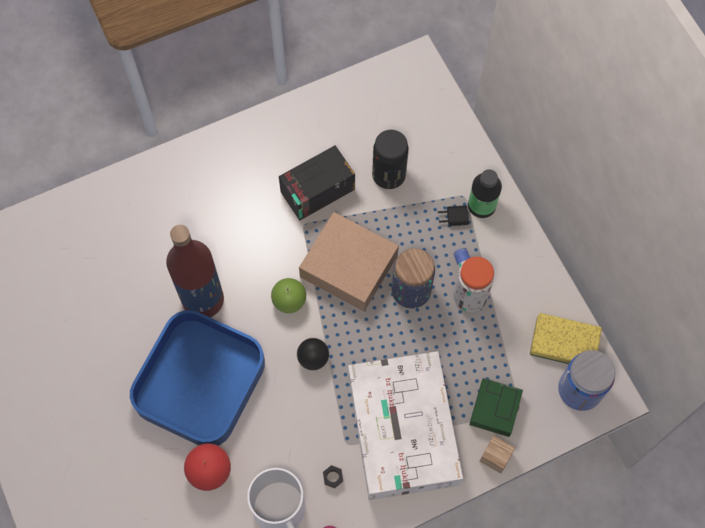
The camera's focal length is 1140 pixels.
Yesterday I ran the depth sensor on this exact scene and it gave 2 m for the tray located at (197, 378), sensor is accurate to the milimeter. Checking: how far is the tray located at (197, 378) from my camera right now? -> 2 m
